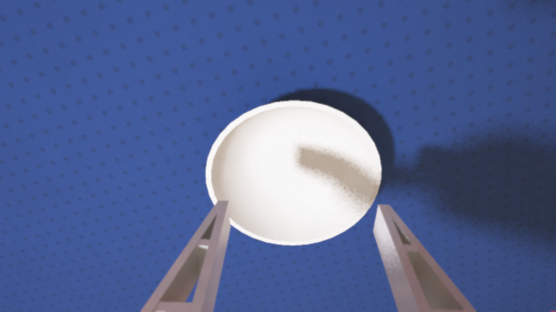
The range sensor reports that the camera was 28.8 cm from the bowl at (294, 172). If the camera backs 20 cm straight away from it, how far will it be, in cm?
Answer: 48.8 cm.
